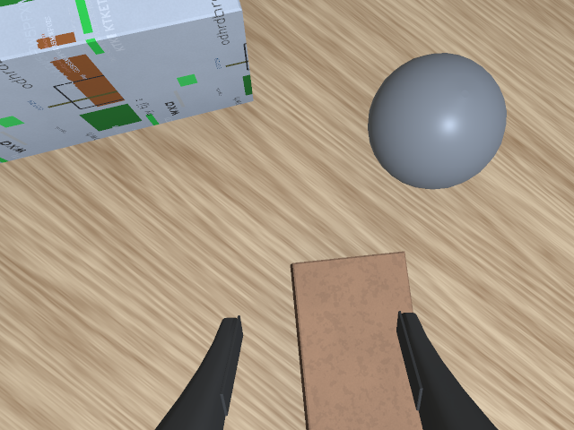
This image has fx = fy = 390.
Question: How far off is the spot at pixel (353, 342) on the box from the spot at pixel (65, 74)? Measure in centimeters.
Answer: ~17.6 centimetres

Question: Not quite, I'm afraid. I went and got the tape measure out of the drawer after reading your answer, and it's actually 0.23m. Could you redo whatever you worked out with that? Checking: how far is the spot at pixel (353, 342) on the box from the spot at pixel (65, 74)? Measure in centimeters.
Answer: 23 centimetres

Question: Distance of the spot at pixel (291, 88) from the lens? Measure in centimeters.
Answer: ~32.3 centimetres

